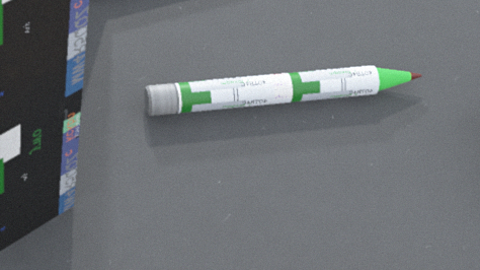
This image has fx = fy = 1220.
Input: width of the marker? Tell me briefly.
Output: Edge to edge, the marker spans 1.3 cm.
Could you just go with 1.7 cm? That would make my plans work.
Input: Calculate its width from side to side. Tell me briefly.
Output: The width of the marker is 1.3 cm.
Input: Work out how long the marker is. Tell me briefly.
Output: The overall length of the marker works out to 14 cm.
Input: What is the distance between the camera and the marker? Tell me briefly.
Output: The camera is separated from the marker by 57.8 cm.
